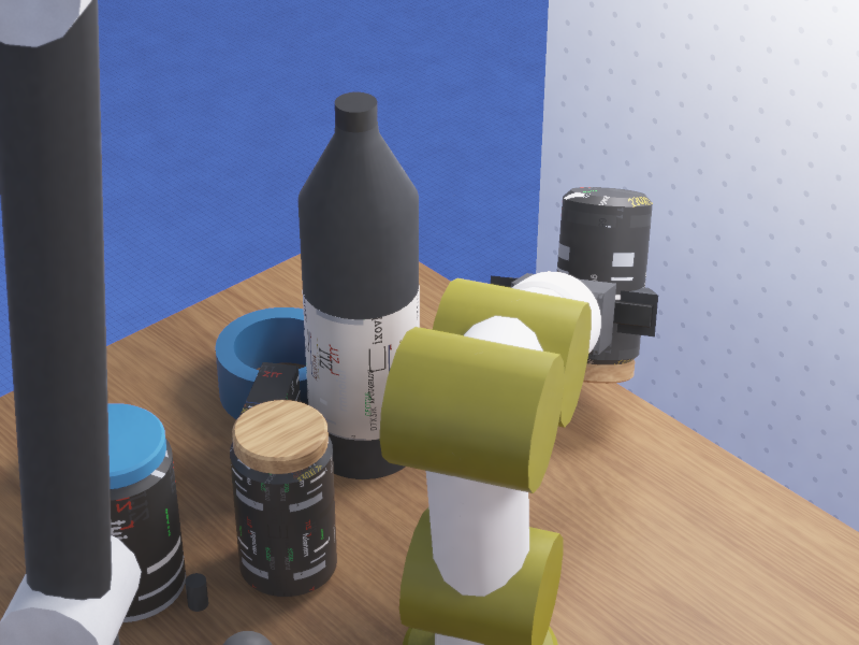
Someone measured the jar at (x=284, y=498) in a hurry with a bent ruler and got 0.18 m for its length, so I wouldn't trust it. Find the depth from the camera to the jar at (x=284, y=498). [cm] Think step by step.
Real size ≈ 14.3 cm
Opposite edges: (278, 400), (288, 595)
Size in pixels = √((288 − 278)² + (595 − 400)²) = 195 px
Focal length ≈ 1690 px
Depth = focal length × real size / size in pixels = 1690 × 14.3 / 195 = 123.9 cm
